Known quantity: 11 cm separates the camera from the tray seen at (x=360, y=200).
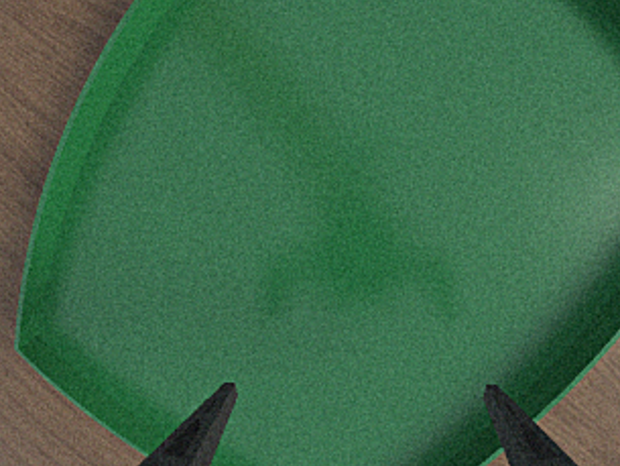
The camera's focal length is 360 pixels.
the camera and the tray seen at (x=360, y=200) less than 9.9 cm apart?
No.
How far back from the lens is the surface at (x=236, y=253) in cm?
11.9 cm.
